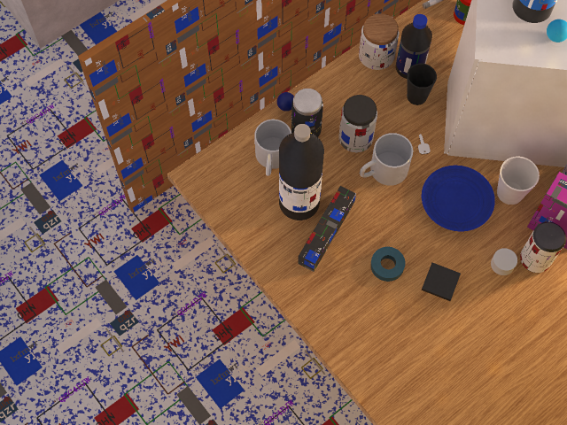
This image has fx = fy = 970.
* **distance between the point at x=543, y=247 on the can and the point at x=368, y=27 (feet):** 2
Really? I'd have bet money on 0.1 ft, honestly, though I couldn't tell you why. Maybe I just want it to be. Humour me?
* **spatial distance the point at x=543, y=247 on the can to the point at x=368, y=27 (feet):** 2
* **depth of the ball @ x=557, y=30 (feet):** 5.8
